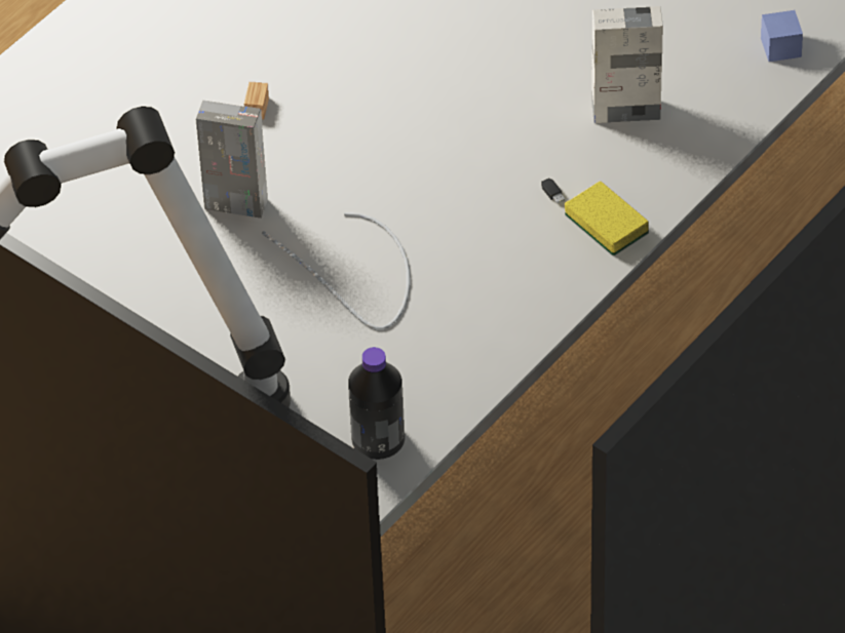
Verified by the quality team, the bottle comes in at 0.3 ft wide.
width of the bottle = 0.3 ft
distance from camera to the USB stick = 23.6 ft
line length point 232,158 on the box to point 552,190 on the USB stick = 2 ft
